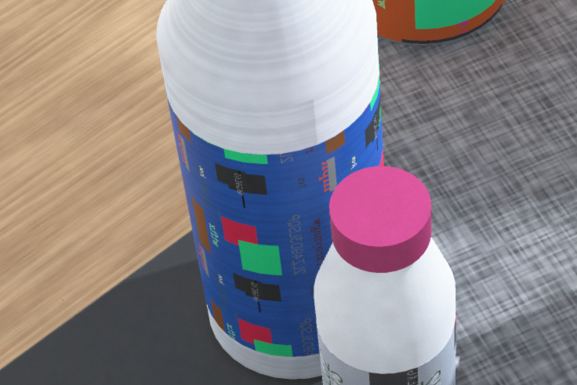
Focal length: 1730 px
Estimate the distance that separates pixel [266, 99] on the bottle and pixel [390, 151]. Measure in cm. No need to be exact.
Roughly 19 centimetres
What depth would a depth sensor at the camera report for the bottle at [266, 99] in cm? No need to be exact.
Roughly 52 centimetres
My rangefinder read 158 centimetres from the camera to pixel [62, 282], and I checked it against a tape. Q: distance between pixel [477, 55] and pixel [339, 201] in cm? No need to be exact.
Roughly 25 centimetres
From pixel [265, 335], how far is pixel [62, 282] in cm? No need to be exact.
Roughly 93 centimetres
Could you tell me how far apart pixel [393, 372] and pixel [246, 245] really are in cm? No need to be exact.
Roughly 8 centimetres
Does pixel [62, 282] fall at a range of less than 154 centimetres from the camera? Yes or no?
No
